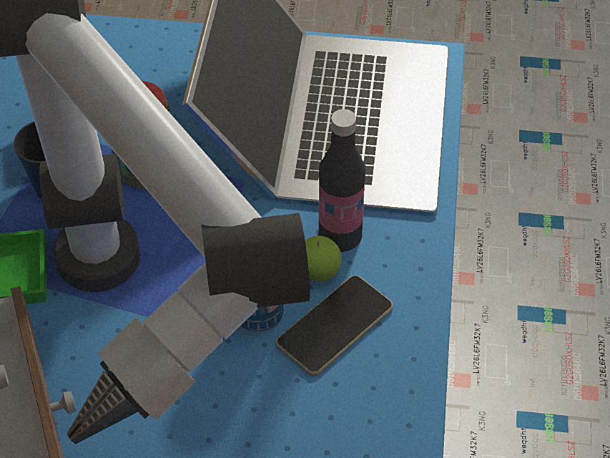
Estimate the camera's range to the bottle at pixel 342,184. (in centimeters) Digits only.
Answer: 150
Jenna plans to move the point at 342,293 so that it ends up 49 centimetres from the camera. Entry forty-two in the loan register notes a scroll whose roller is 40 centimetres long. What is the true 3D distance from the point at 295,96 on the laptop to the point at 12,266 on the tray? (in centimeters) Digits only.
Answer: 49
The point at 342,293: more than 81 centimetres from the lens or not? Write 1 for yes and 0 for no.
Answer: 1
